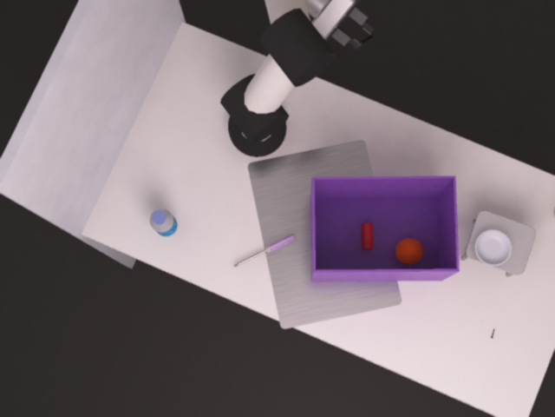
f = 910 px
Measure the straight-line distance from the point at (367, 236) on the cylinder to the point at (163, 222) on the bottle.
0.46 m
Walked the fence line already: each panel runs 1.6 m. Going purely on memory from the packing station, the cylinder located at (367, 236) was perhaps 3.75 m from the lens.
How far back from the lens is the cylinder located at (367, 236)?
2.07 m
